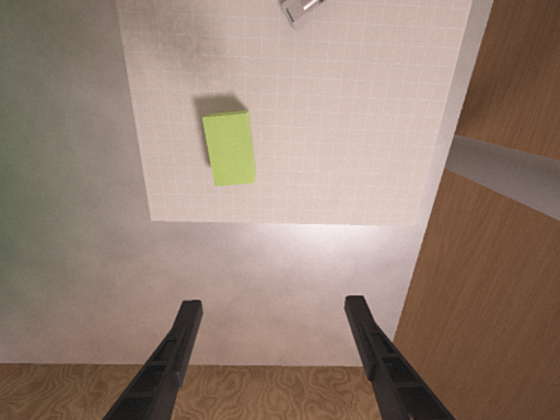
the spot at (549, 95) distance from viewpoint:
92 centimetres
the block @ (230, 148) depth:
30 centimetres
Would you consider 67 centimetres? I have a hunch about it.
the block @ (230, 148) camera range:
30 centimetres
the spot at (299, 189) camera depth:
38 centimetres
